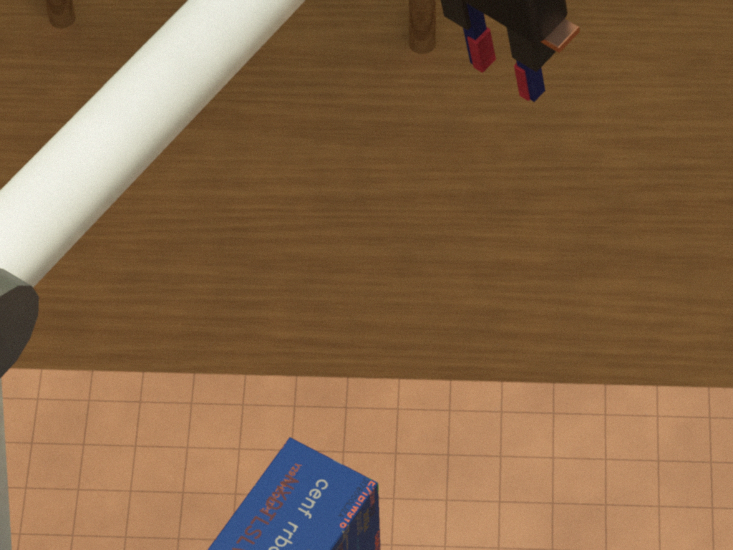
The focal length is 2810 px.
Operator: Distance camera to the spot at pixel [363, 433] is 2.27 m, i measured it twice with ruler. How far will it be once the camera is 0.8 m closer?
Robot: 1.47 m
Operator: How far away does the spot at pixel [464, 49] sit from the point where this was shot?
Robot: 3.84 m
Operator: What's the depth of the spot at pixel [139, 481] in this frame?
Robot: 2.25 m
